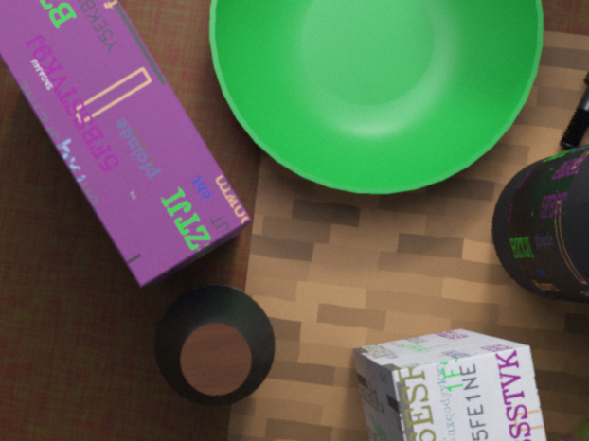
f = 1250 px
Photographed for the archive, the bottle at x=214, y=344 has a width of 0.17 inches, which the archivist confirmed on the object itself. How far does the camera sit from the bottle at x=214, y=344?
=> Its depth is about 20.7 inches.
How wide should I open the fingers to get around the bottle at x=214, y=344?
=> Roughly 2.3 inches. The 0.17 inches figure must have the wrong number or unit.
